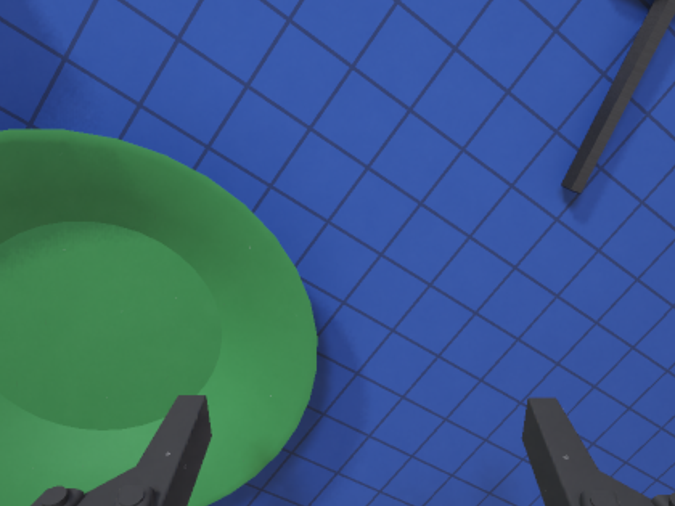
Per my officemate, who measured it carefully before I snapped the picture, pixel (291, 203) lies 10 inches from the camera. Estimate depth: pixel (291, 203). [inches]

10

